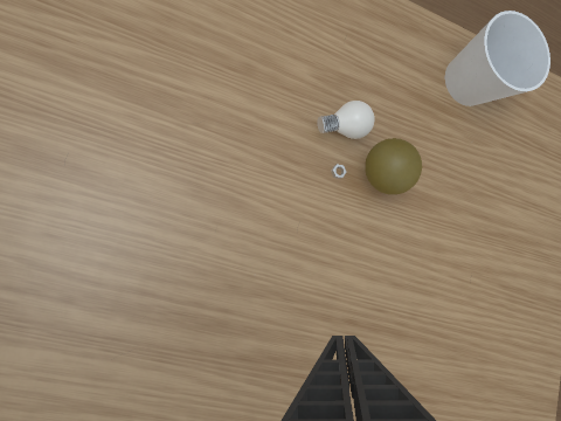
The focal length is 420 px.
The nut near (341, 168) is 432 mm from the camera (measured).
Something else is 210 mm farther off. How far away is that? 642 mm
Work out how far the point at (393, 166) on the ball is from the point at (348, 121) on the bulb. 63 mm
